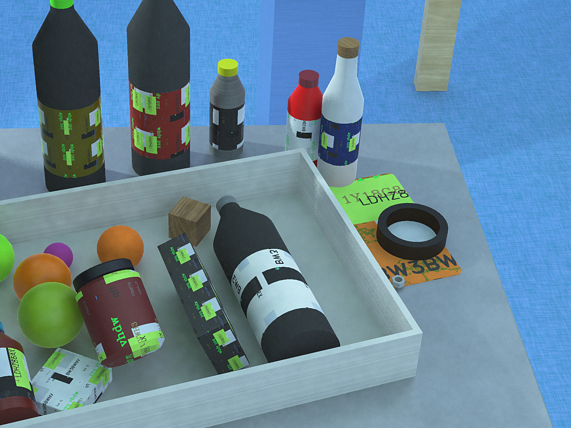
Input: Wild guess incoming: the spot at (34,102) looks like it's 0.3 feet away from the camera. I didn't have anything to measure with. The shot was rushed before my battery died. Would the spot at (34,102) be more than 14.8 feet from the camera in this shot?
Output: no
